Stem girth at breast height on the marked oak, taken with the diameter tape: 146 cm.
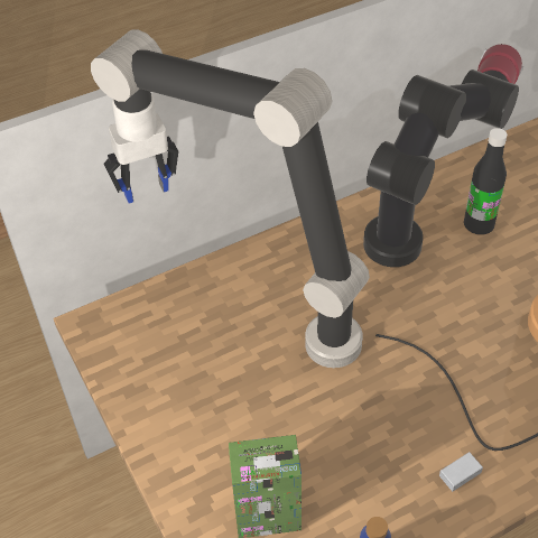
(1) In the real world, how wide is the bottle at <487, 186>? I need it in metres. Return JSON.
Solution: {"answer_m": 0.06}
